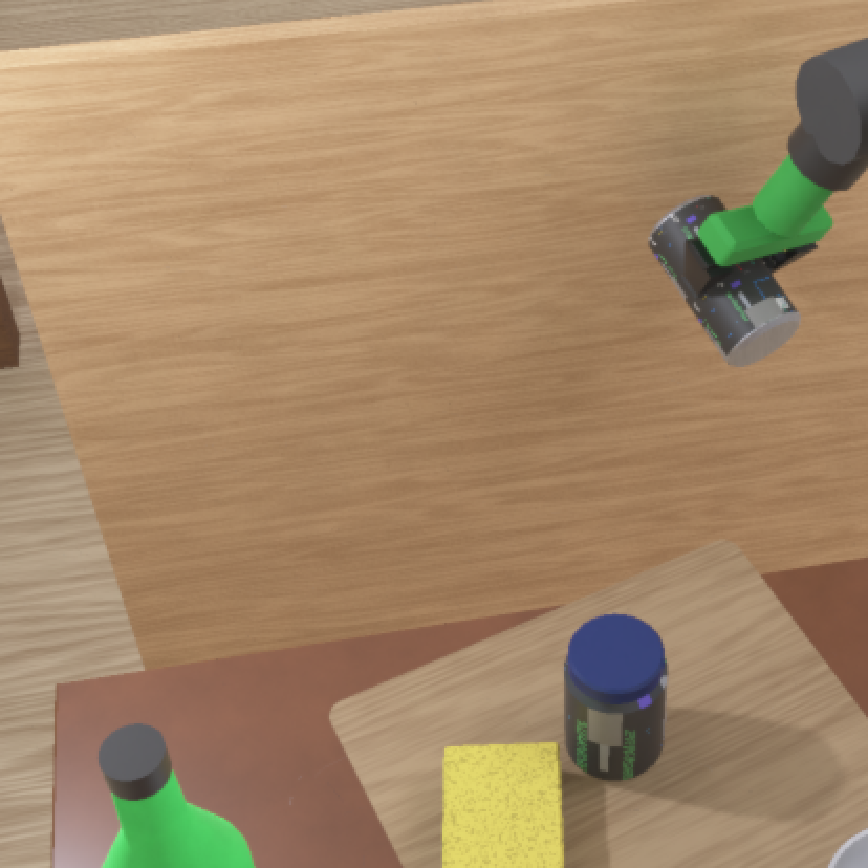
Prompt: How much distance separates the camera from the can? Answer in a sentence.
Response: The can has a depth from the camera of 128.2 cm.

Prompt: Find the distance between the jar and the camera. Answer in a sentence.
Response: The distance between the lens and the jar is 104.5 cm.

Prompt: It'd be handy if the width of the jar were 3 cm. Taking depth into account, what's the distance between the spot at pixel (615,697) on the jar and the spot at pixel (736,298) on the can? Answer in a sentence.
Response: In the real scene, the spot at pixel (615,697) on the jar and the spot at pixel (736,298) on the can are separated by 35.8 cm, point to point.

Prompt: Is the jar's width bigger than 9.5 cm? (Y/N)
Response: N

